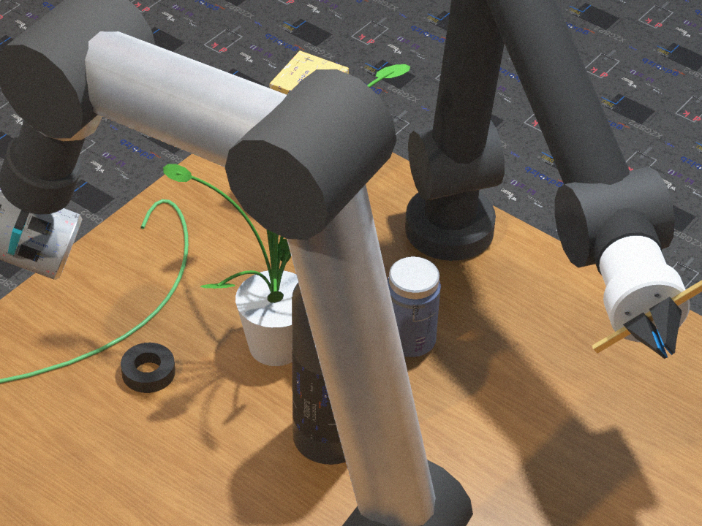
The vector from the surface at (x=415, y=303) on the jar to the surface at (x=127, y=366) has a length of 0.35 m.
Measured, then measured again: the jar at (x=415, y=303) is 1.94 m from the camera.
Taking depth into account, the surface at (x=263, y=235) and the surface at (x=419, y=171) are 0.23 m apart.
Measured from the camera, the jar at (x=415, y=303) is 1.94 m away.
